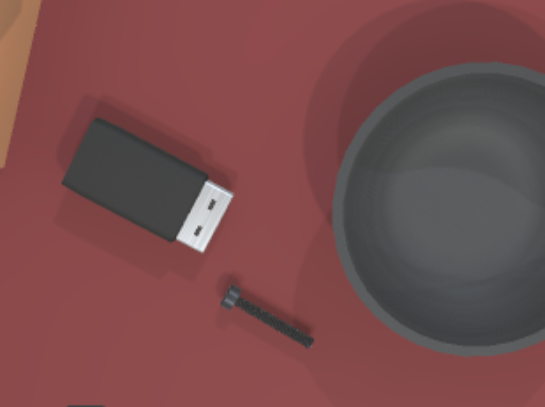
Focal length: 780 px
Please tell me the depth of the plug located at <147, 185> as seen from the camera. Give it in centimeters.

~23.2 centimetres

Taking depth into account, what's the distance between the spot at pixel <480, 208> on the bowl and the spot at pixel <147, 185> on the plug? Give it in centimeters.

~10.2 centimetres

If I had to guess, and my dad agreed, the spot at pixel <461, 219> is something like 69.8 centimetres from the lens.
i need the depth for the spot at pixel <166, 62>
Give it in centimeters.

~24.1 centimetres

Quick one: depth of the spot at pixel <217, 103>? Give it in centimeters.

~24.2 centimetres

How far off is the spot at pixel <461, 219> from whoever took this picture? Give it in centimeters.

~24.1 centimetres

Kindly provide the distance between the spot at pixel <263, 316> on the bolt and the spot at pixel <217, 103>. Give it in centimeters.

~6.8 centimetres

